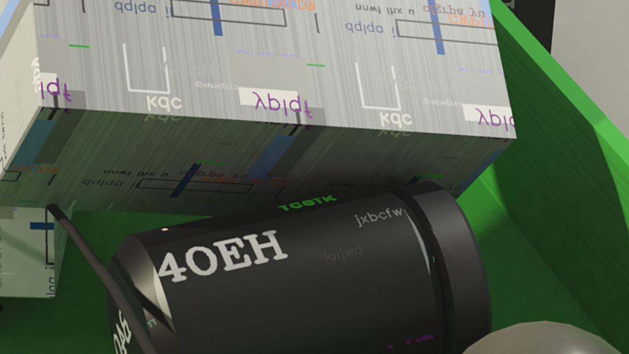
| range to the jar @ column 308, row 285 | 62 centimetres |
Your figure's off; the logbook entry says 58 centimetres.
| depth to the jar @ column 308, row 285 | 58 centimetres |
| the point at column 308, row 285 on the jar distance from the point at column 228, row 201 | 6 centimetres |
